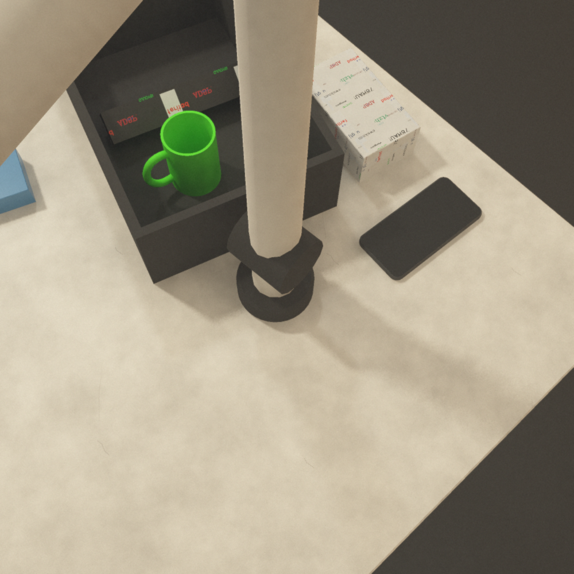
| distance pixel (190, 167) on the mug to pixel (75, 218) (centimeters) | 17.5 |
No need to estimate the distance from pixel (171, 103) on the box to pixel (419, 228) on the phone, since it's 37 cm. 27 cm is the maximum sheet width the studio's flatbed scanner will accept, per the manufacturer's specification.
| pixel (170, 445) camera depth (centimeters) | 79 |
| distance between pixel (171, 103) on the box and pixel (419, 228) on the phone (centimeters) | 37 |
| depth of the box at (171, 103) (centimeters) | 92.8 |
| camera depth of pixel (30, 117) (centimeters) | 30 |
